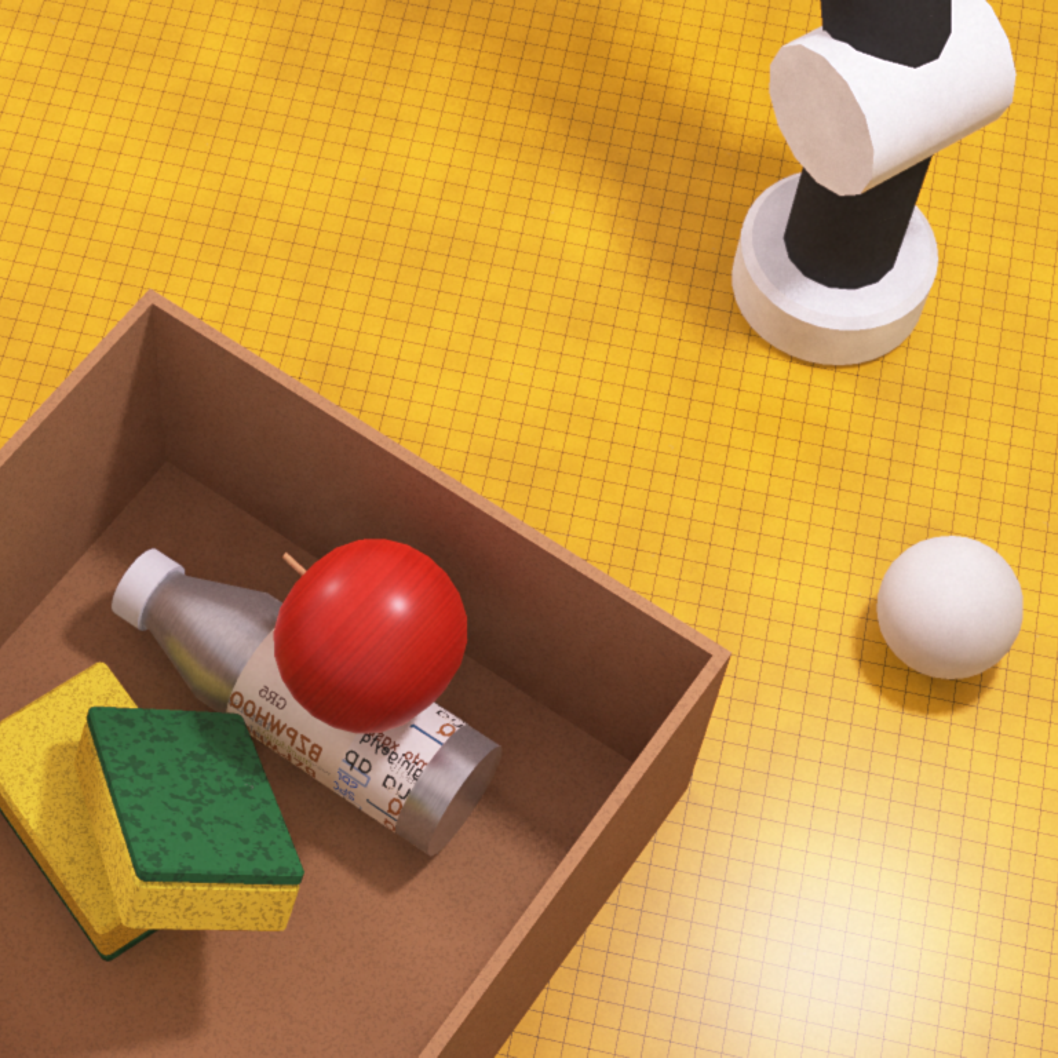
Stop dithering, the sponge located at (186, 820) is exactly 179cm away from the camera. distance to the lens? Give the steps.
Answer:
Distance from the camera = 179.0 cm, as given
Answer: 179.0 cm
